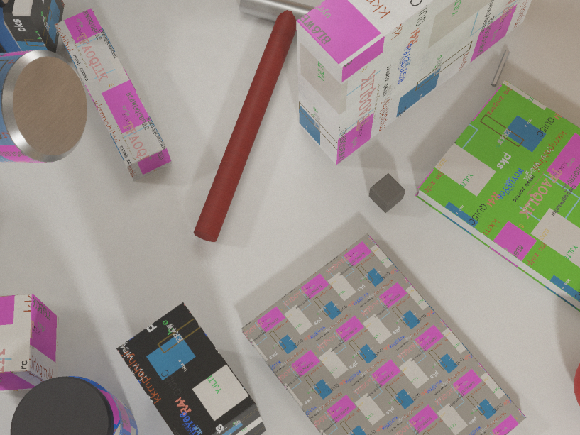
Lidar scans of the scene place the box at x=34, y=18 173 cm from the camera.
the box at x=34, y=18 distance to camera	173 cm.
